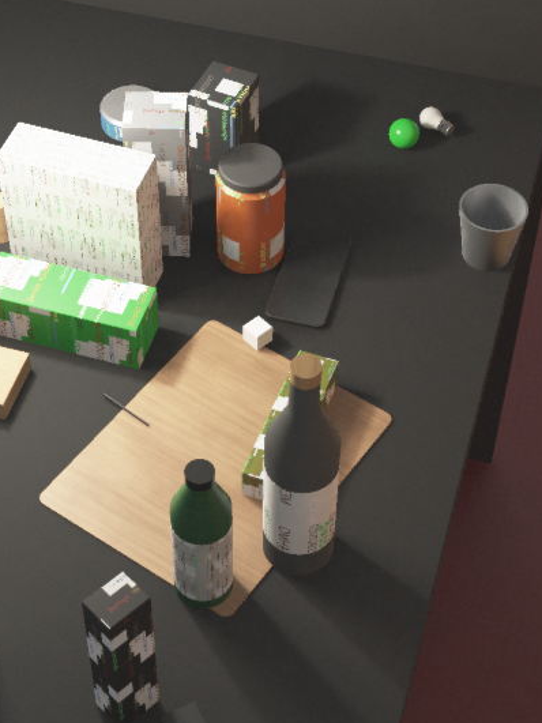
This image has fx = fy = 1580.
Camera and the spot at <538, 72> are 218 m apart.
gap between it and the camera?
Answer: Roughly 218 centimetres. The 218 m figure must have the wrong number or unit.
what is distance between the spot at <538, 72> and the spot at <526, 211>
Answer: roughly 34 centimetres
